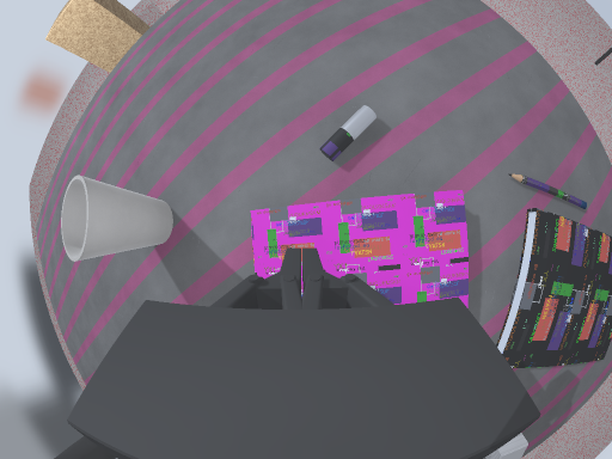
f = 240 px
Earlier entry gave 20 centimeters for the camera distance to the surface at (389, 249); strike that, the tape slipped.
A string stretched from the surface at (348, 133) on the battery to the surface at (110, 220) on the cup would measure 18.9 centimeters.
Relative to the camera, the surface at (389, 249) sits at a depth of 15.1 centimeters.
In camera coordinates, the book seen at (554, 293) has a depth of 12 centimeters.
